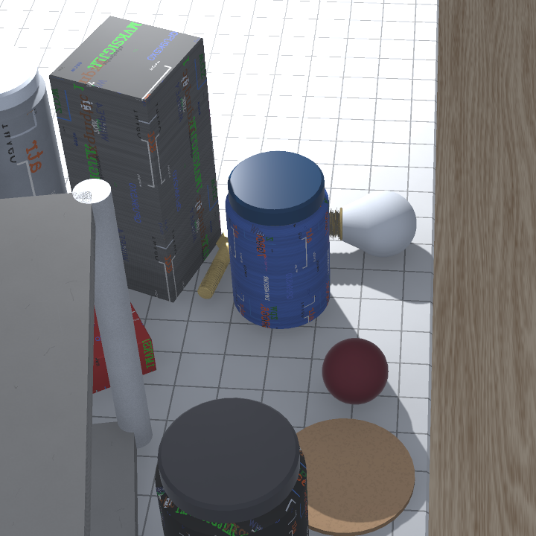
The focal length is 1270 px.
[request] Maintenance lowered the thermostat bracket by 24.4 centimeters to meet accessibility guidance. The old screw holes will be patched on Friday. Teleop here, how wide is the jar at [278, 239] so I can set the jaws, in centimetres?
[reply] 6.9 centimeters.
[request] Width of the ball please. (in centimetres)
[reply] 4.3 centimeters.
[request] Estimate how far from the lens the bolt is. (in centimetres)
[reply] 94.1 centimeters.
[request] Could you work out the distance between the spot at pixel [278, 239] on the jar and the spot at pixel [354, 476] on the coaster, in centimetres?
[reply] 16.4 centimeters.
